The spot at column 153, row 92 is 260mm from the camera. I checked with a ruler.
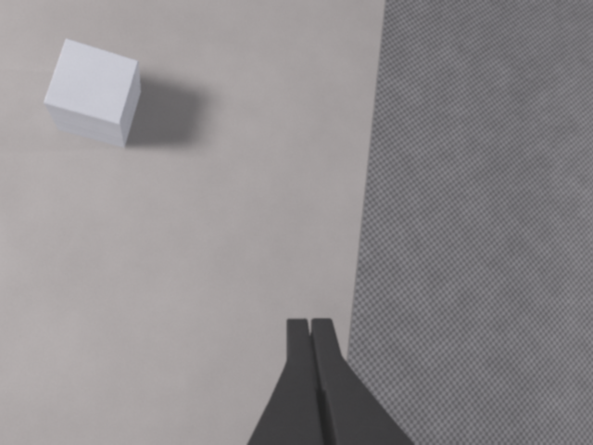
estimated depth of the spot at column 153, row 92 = 260mm
